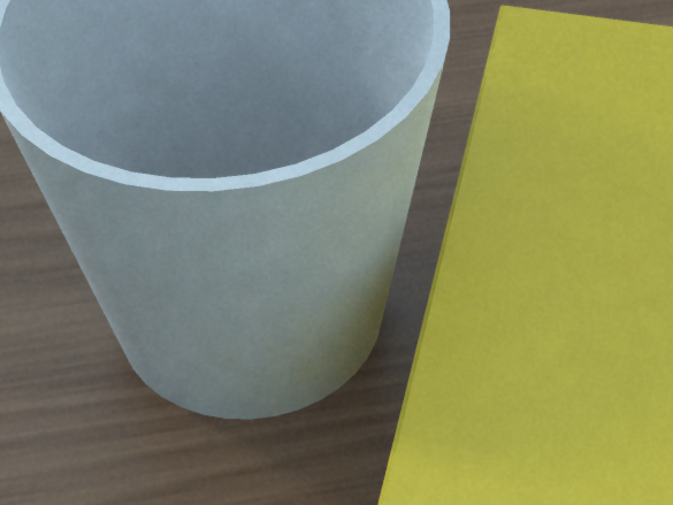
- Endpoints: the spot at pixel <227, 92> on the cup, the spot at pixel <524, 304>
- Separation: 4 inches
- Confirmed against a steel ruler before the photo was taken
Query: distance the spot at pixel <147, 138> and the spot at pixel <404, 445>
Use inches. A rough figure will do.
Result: 5 inches
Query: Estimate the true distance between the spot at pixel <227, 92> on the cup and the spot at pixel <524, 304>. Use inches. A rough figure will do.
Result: 4 inches
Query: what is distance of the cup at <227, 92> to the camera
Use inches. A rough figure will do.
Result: 14 inches
